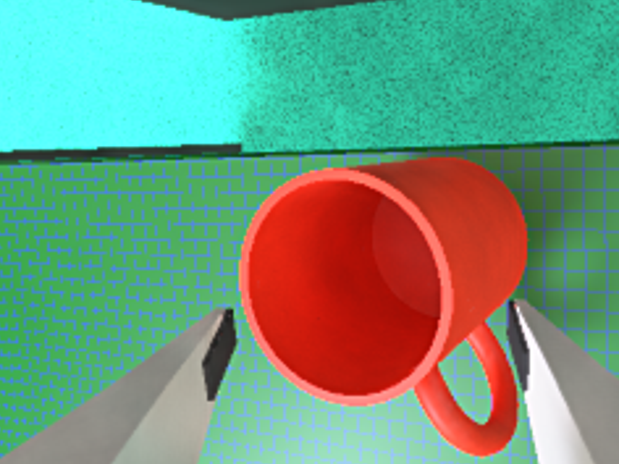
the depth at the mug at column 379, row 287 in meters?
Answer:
0.284 m
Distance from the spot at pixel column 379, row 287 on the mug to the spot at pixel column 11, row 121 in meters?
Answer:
1.437 m
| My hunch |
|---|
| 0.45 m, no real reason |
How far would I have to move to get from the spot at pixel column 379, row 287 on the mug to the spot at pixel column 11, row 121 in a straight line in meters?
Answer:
1.437 m
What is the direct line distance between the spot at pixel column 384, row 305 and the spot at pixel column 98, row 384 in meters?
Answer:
0.199 m
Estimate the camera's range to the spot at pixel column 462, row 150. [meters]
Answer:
0.267 m
